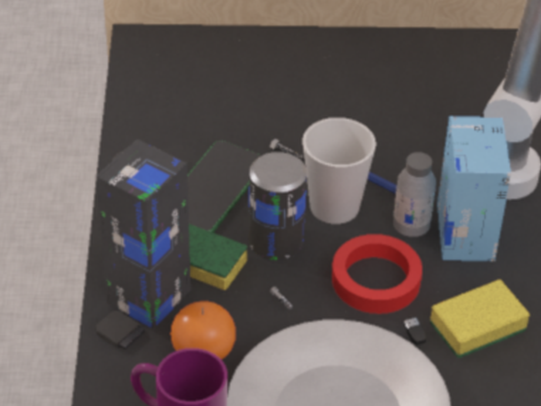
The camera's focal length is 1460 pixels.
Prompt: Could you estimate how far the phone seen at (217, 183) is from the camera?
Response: 1.83 m

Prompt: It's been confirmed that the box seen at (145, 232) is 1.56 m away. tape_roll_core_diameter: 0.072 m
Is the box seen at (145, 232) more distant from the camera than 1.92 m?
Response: no

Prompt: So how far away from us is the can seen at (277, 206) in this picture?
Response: 1.68 m

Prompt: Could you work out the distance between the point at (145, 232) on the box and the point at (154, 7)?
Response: 0.58 m

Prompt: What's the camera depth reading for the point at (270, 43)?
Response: 2.05 m

